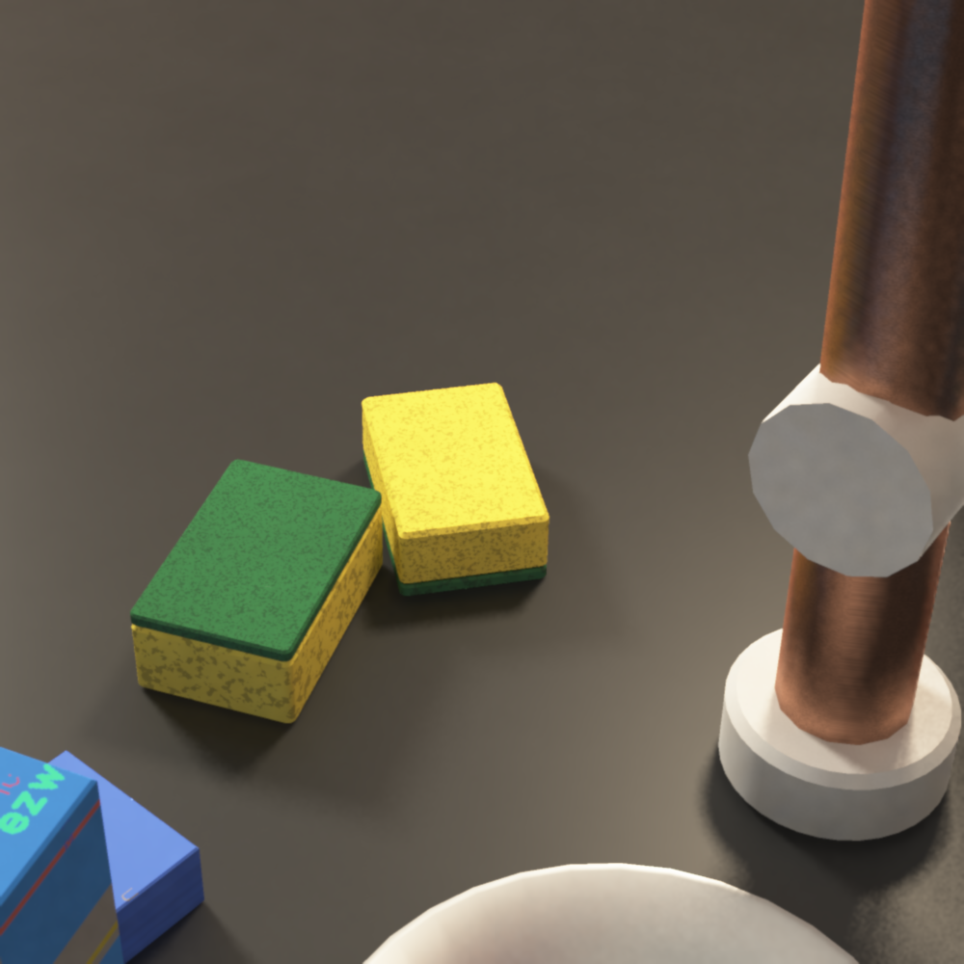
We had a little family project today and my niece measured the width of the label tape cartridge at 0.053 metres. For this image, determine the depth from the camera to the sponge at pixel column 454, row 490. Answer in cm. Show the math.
Physical size ≈ 6.4 cm
Opposite edges: (382, 497), (534, 477)
Size in pixels = sqrt((534 - 382)^2 + (497 - 477)^2) = 153 px
Focal length ≈ 2130 px
Depth = focal length * physical size / size in pixels = 2130 * 6.4 / 153 = 89.1 cm
